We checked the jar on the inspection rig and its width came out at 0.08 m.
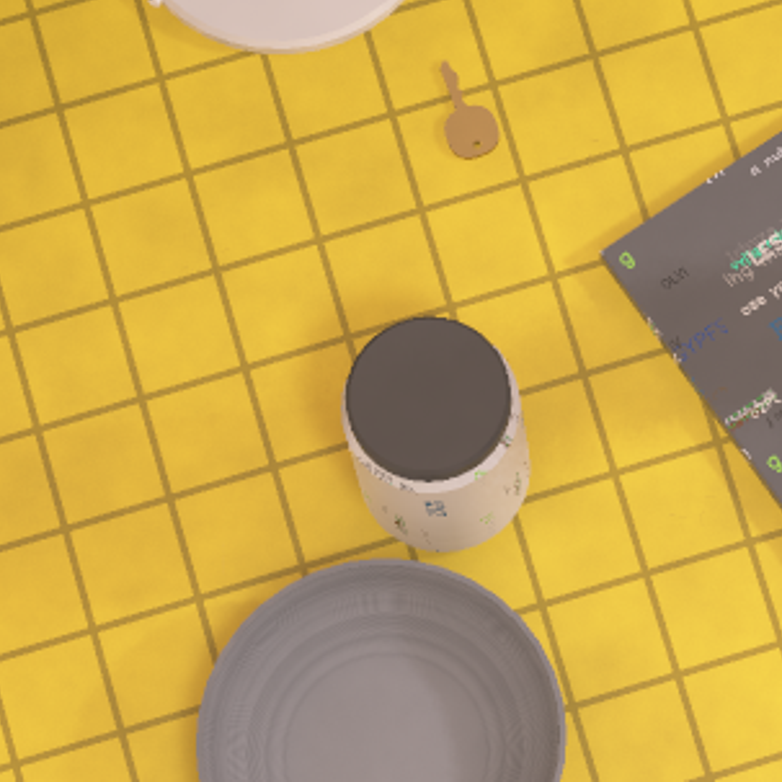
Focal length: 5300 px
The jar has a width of 0.08 m.
